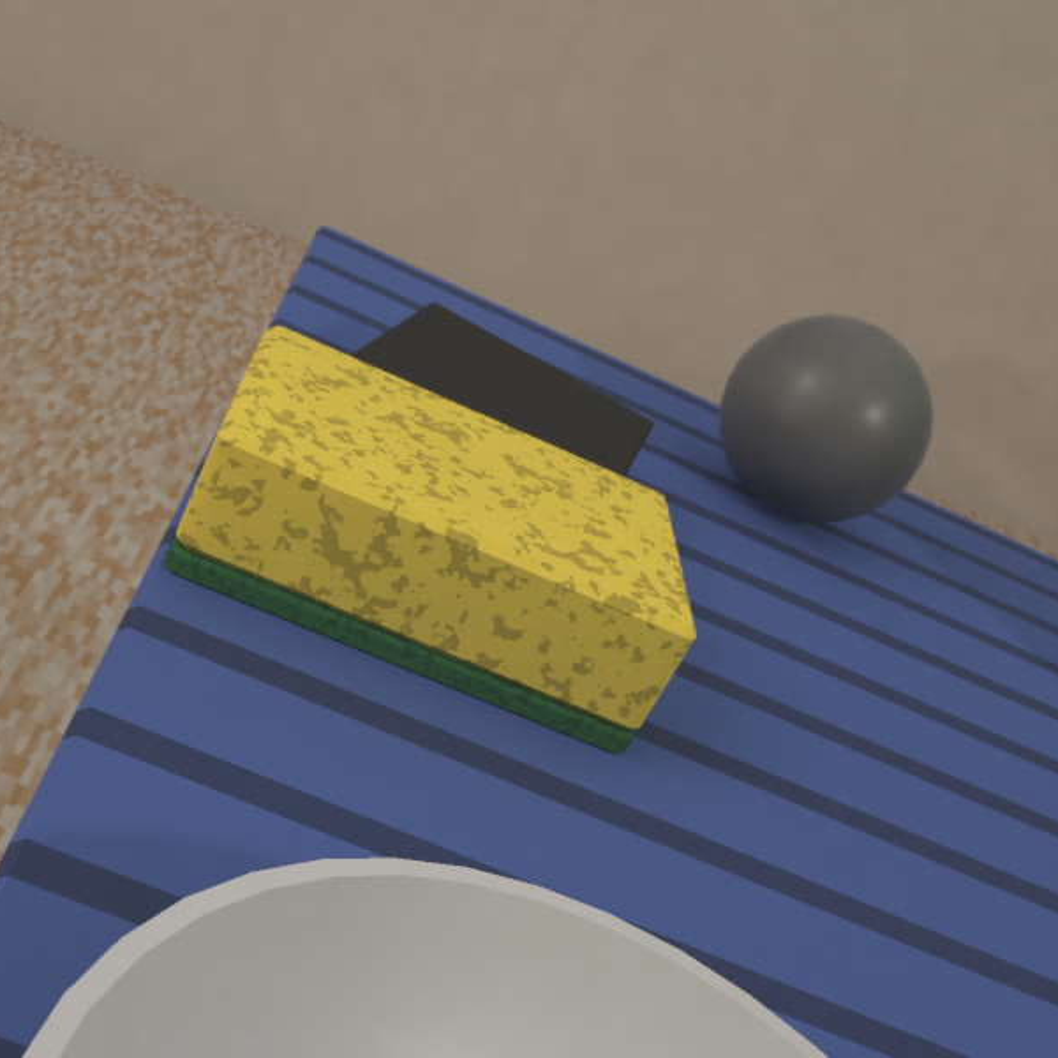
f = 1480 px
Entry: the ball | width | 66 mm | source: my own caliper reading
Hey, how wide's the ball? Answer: 66 mm
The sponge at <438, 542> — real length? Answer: 105 mm
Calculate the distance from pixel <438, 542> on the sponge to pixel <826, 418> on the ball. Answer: 204 mm
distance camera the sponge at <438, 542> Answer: 297 mm
